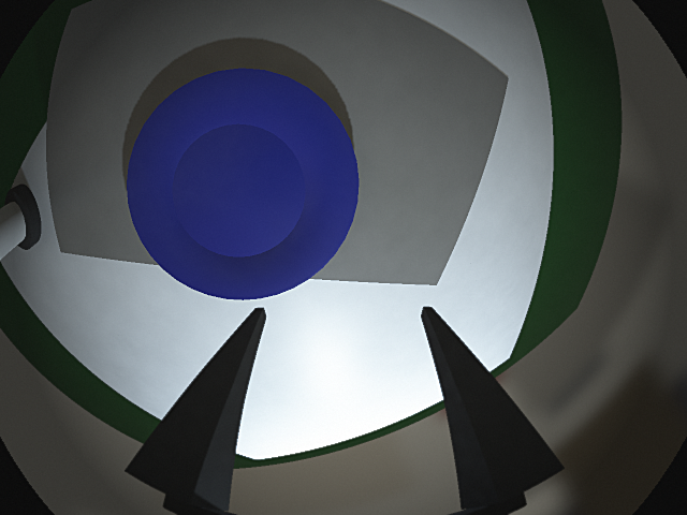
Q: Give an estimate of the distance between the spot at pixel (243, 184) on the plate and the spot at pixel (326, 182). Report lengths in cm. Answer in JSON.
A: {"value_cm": 7.6}
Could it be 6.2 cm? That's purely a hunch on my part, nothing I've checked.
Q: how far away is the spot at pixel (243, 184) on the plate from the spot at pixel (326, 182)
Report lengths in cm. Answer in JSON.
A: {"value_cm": 7.6}
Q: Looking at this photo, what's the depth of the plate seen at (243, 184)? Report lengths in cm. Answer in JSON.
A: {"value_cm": 19.7}
